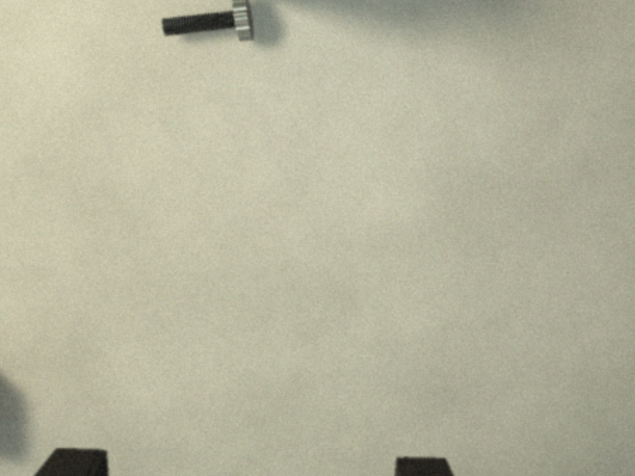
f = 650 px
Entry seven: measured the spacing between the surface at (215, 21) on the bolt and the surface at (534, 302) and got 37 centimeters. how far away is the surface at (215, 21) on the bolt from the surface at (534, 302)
Taking depth into account, the surface at (215, 21) on the bolt and the surface at (534, 302) are 37 centimeters apart.
